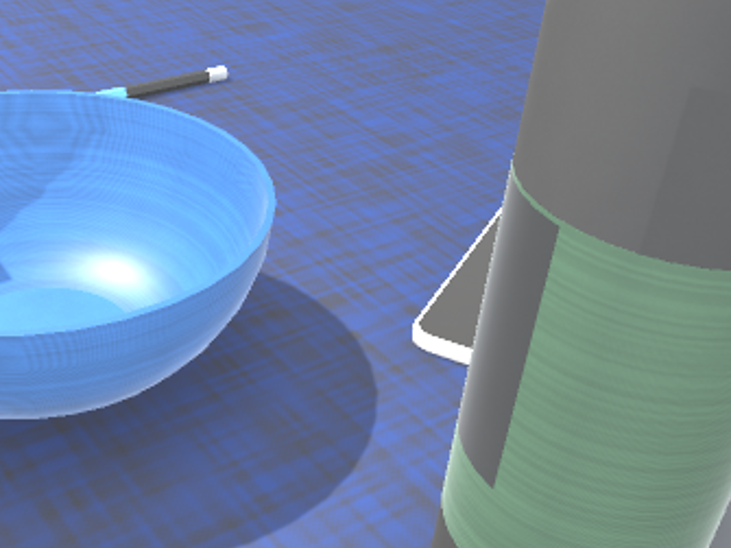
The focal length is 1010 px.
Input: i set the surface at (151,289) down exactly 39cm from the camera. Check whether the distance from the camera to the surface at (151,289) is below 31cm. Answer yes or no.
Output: No.
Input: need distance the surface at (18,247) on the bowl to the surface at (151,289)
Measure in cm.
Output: 5.8cm.
